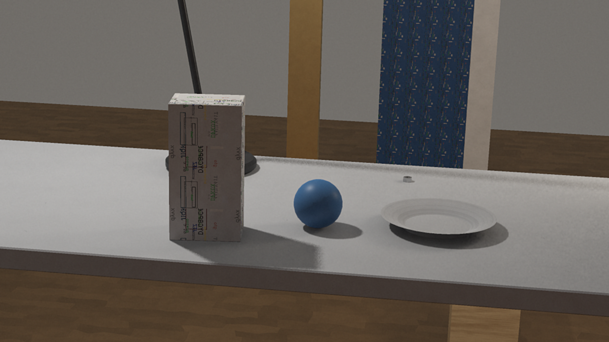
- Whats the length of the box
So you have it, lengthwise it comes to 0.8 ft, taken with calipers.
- 0.8 ft
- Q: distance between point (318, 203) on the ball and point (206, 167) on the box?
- 0.7 ft
